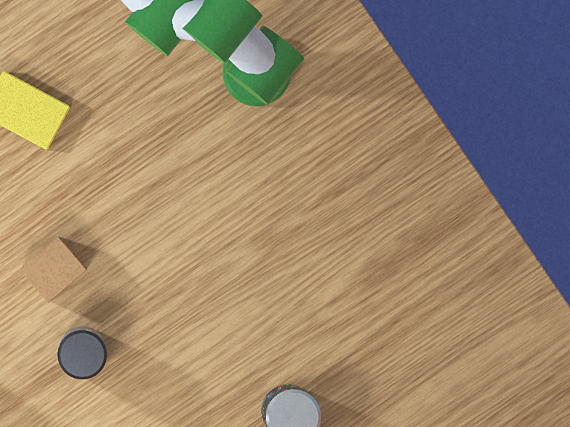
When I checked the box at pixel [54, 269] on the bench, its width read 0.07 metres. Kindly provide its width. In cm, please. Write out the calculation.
True size ≈ 7.0 cm, as given
So the width is 7.0 cm.
